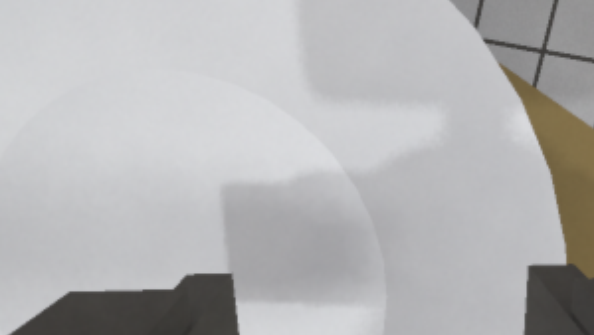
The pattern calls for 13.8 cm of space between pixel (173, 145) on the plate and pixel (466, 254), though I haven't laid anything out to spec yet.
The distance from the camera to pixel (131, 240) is 15.7 cm.
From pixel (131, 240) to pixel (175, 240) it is 1.4 cm.
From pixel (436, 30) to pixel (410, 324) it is 7.9 cm.
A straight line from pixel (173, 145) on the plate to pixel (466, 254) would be 8.7 cm long.
